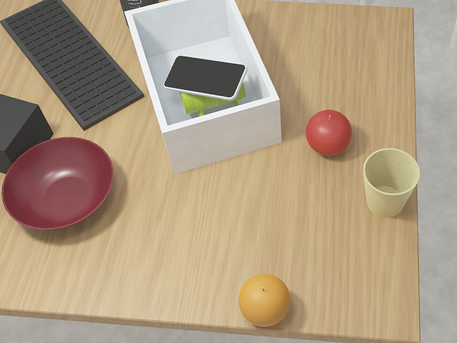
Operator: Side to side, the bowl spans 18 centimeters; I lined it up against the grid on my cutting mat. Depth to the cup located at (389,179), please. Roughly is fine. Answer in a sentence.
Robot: Along the camera's viewing axis, the cup located at (389,179) is 108 centimeters out.
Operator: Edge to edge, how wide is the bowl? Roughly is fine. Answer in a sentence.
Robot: The span of the bowl from edge to edge is 18 centimeters.
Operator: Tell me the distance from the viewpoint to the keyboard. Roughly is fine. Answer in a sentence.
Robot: Along the camera's viewing axis, the keyboard is 125 centimeters out.
